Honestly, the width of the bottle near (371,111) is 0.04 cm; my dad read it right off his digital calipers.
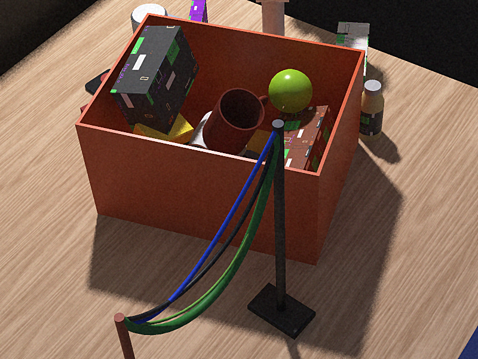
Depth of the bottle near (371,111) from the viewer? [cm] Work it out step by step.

0.04 cm can't be right, so I'll go by the picture.
Real span ≈ 4.1 cm
Opposite edges: (361, 109), (383, 111)
Span in the image = √((383 - 361)² + (111 - 109)²) = 22 px
Focal length ≈ 880 px
Depth = focal length × real span / span in the image = 880 × 4.1 / 22 = 164.0 cm
